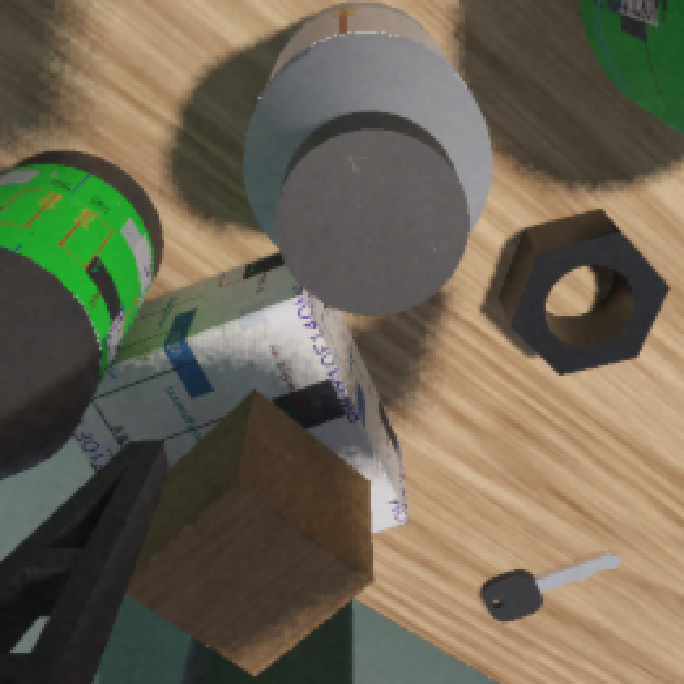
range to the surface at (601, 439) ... 0.274 metres
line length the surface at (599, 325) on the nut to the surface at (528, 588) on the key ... 0.107 metres
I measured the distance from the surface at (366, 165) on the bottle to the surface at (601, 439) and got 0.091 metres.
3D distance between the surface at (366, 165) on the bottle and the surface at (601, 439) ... 0.091 metres
